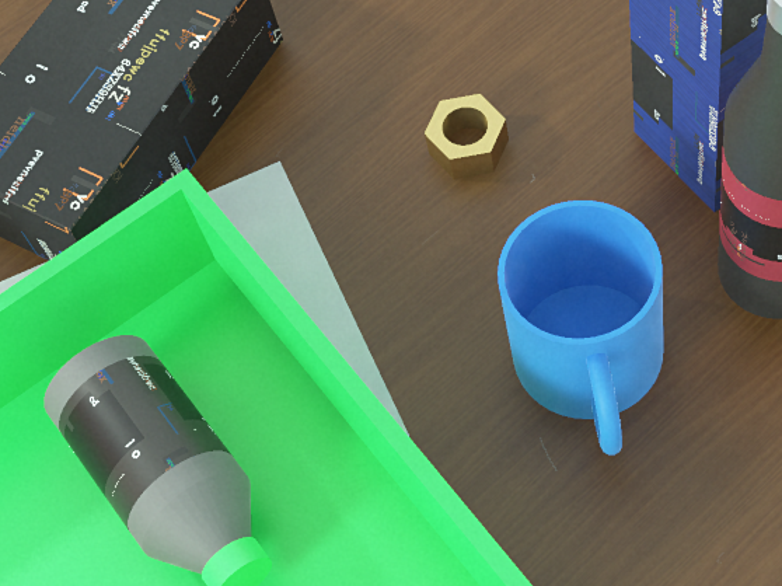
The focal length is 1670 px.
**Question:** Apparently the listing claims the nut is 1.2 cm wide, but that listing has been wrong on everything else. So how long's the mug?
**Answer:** ~10.9 cm

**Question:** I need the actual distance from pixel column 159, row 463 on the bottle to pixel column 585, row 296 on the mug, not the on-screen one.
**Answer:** ~23.2 cm

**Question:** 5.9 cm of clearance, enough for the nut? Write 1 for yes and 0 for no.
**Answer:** 1

